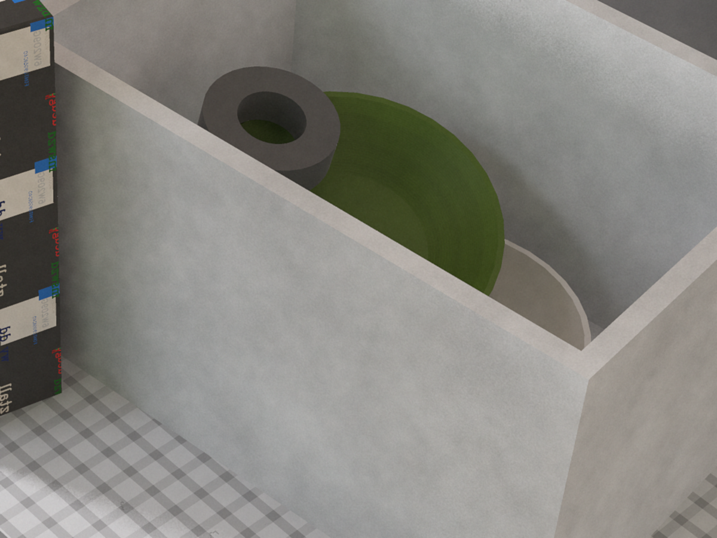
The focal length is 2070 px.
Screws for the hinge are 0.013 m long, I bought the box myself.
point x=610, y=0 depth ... 1.219 m
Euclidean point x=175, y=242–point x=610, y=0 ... 0.447 m
